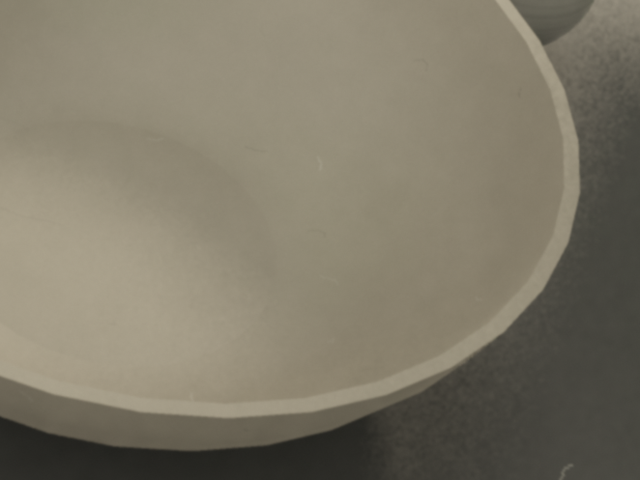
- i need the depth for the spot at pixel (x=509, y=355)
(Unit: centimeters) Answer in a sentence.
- Measured from the camera, the spot at pixel (x=509, y=355) is 48.2 centimeters away.
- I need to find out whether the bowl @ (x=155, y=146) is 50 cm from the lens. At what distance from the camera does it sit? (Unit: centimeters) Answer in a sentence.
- The depth of the bowl @ (x=155, y=146) is 49.5 centimeters.
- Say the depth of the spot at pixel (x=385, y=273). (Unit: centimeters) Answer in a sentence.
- Along the camera's viewing axis, the spot at pixel (x=385, y=273) is 47.3 centimeters out.
